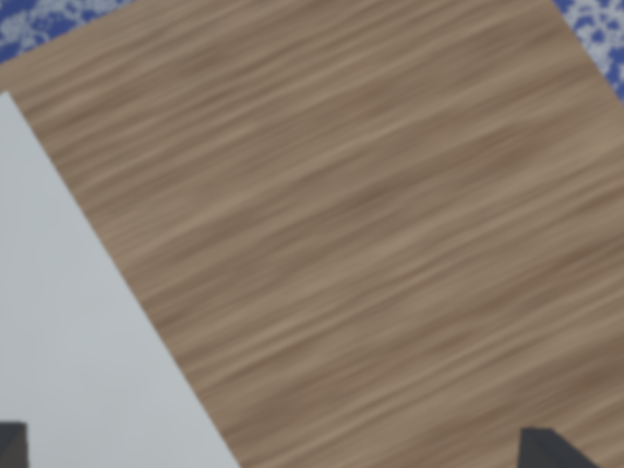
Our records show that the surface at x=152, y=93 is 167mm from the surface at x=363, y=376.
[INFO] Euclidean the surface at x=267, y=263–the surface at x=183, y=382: 65mm
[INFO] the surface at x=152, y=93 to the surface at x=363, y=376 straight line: 167mm
